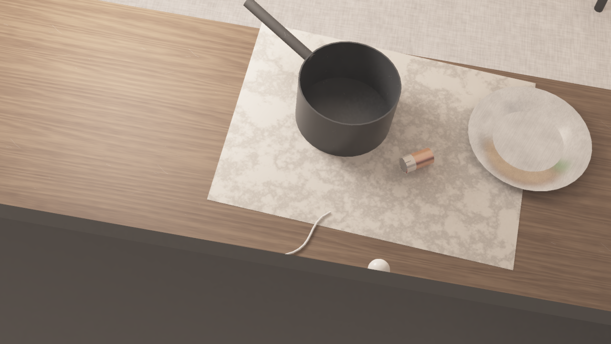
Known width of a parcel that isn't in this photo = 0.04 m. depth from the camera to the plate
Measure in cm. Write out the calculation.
Actual size ≈ 25.1 cm
Edges: (471, 112), (587, 164)
Size in pixels = √((587 − 471)² + (164 − 112)²) = 127 px
Focal length ≈ 1050 px
Depth = focal length × actual size ÷ size in pixels = 1050 × 25.1 ÷ 127 = 207.5 cm
